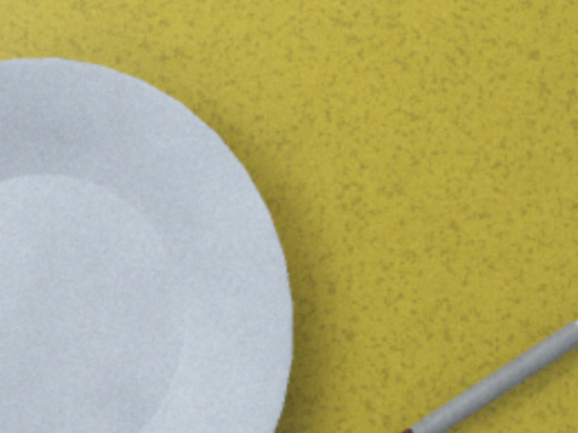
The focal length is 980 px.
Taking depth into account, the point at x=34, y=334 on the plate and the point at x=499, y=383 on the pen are 186mm apart.
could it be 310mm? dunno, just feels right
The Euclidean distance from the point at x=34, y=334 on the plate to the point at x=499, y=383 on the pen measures 186mm.
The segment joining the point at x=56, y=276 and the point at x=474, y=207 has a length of 173mm.
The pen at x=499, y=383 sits 387mm from the camera.
